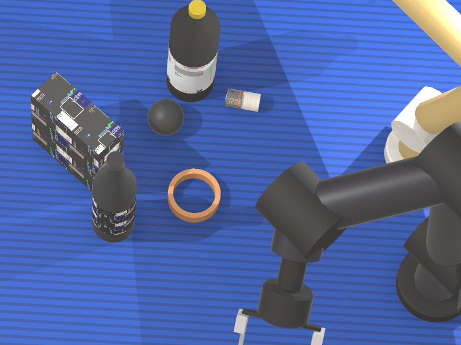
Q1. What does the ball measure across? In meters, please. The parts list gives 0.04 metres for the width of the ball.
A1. 0.04 metres wide.

